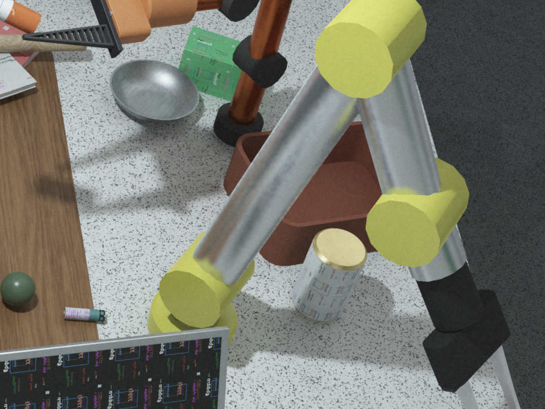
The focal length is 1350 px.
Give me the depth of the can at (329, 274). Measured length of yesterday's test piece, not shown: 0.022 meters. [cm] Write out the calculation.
Real size ≈ 12.6 cm
Edges: (310, 318), (347, 231)
Size in the image = √((347 - 310)² + (318 - 231)²) = 95 px
Distance from the camera = focal length × real size / size in the image = 1350 × 12.6 / 95 = 179.1 cm
